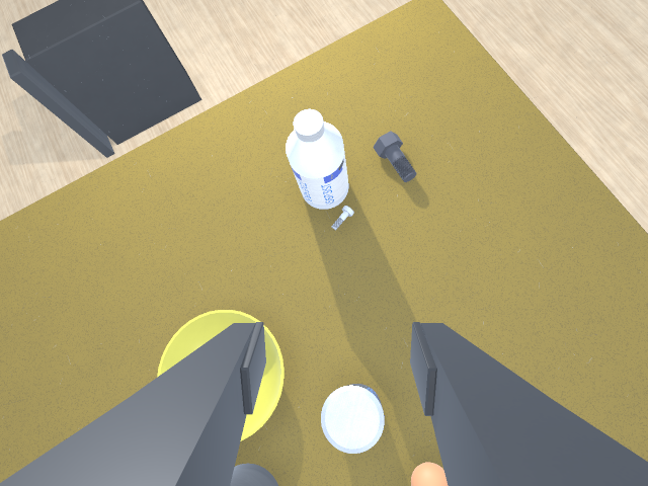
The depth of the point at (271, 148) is 59.5 centimeters.
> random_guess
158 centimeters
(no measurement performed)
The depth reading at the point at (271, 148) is 59.5 centimeters.
